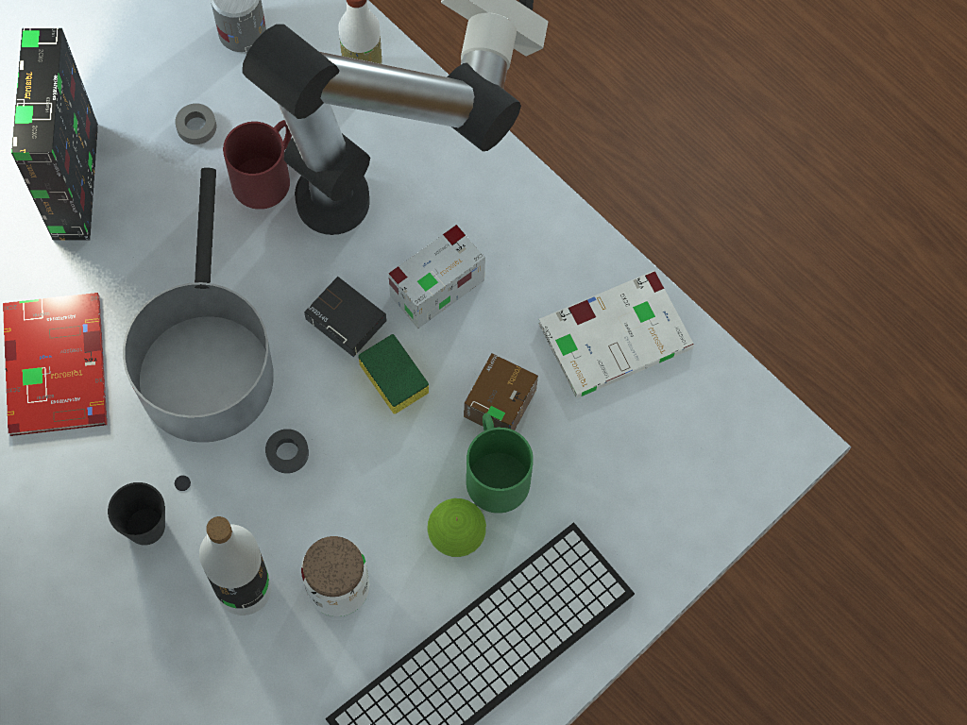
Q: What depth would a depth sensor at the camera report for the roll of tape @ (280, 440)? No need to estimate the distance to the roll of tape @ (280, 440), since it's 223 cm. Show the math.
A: Distance from the camera ~ 223.0 cm (as stated)
There's nothing to calculate: the depth is 223.0 cm.
